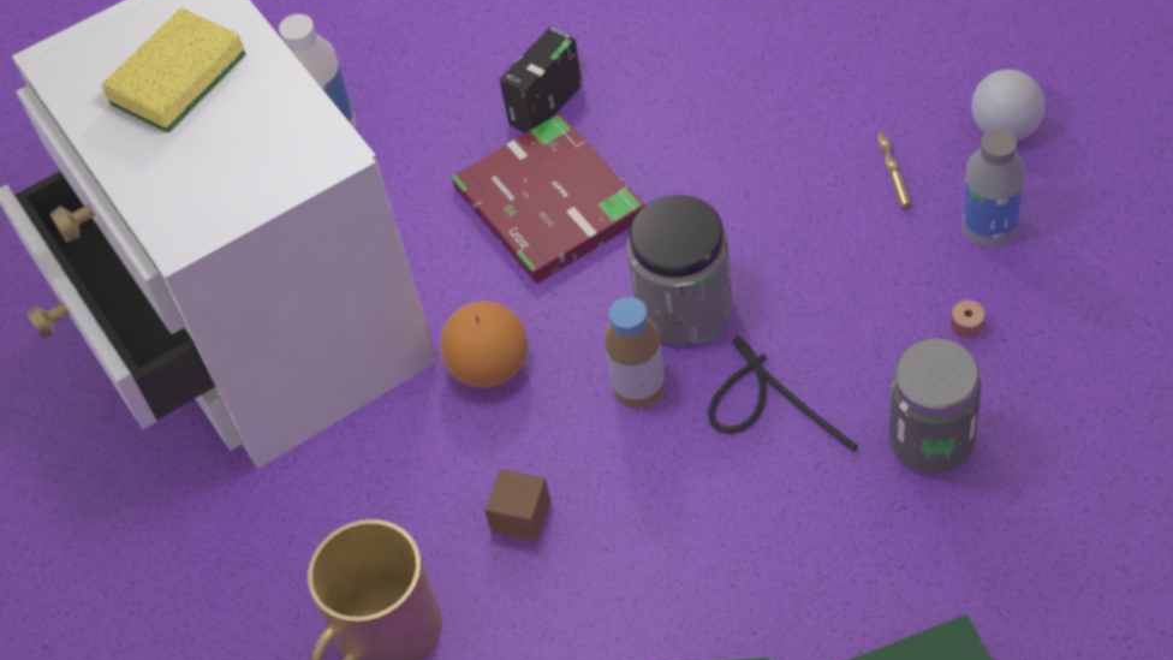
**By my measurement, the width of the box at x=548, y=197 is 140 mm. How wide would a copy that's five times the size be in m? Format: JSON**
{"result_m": 0.7}

